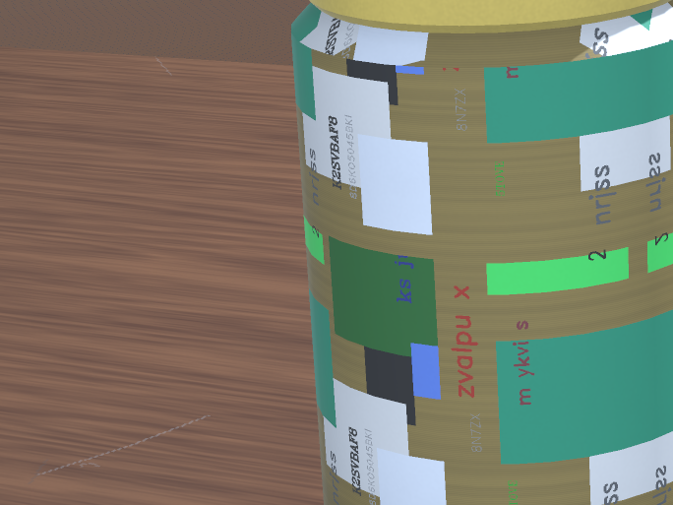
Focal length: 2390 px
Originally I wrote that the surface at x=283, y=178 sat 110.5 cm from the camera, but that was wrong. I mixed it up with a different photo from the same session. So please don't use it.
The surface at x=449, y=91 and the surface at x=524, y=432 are 6.8 cm apart.
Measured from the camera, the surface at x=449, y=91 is 43.3 cm away.
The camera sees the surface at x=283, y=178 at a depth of 79.2 cm.
